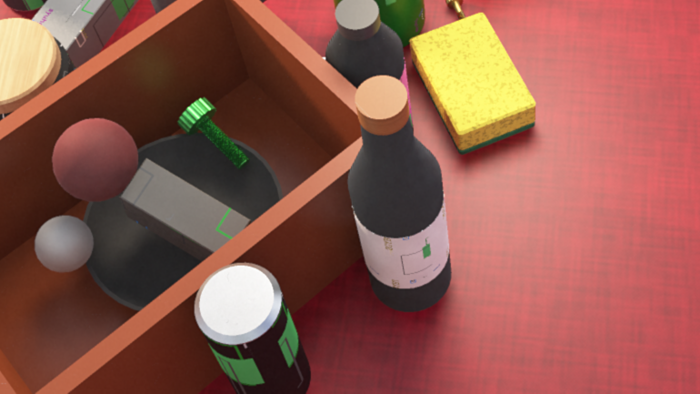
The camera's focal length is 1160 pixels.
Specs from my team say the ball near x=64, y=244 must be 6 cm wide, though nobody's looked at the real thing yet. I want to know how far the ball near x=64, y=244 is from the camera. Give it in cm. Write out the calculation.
Actual span ≈ 3.9 cm
Opposite edges: (35, 243), (93, 243)
Span in the image = 93 - 35 = 58 px
Depth = focal length * actual span / span in the image = 1160 * 3.9 / 58 = 78.0 cm
